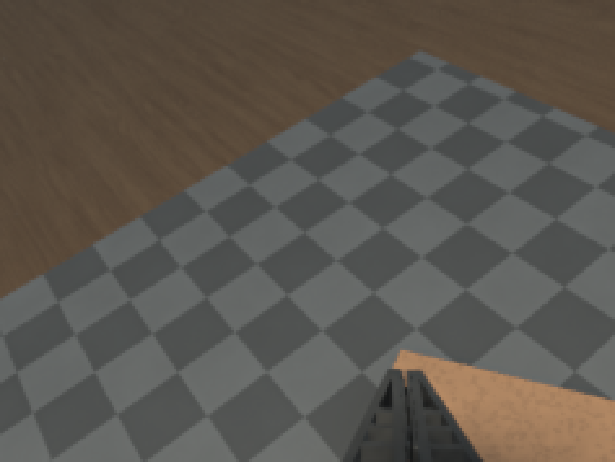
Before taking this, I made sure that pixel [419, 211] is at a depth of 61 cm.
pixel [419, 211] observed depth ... 61 cm
